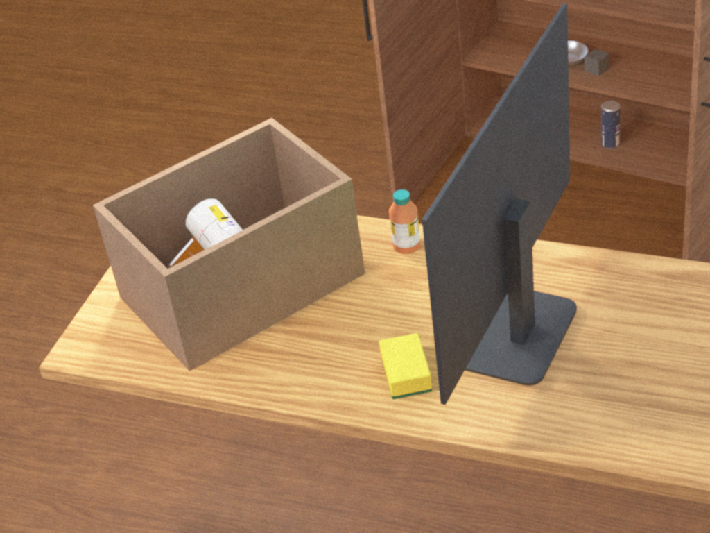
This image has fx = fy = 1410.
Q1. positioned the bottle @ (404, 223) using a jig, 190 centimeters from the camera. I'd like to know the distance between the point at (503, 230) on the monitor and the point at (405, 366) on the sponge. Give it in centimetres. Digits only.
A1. 21

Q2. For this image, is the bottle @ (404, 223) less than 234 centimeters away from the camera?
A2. yes

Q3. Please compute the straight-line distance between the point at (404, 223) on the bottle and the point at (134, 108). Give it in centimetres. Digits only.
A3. 153

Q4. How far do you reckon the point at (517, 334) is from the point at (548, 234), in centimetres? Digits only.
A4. 104

